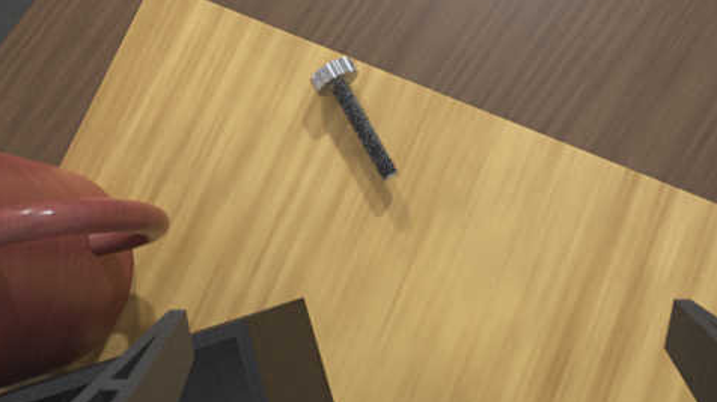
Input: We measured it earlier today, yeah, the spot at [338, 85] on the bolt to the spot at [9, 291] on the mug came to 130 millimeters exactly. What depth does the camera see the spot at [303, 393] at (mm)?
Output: 186
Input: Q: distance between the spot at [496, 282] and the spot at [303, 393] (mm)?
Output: 88
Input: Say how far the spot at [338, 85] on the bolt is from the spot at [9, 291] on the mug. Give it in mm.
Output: 130
